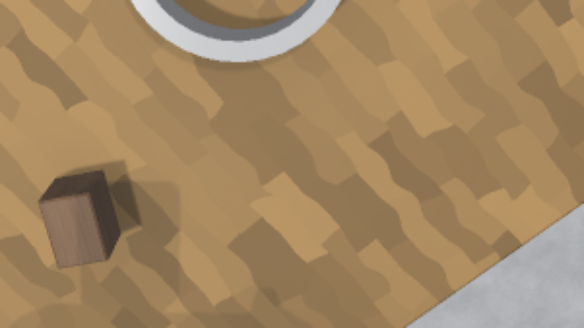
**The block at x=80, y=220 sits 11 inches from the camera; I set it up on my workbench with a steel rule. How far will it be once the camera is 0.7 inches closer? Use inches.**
10.3 inches

